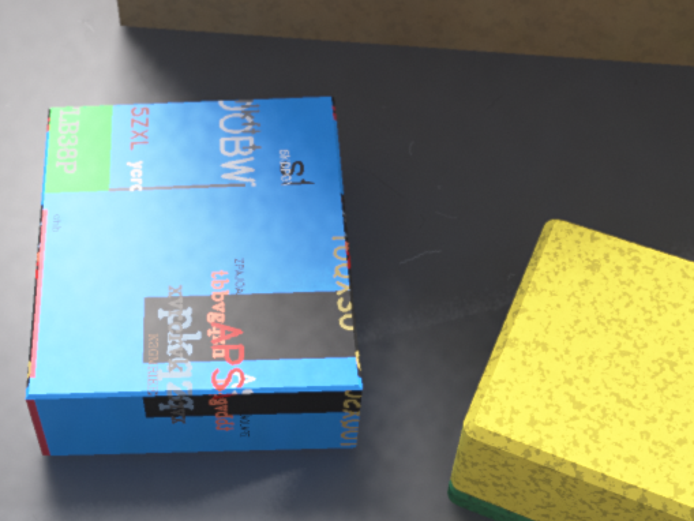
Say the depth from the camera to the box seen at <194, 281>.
Depth: 29.3 cm.
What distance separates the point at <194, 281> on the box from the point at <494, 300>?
That's roughly 7.8 cm.
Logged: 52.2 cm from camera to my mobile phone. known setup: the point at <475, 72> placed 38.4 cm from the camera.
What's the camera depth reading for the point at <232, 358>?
29 cm from the camera.
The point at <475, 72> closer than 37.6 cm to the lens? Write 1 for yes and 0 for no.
0
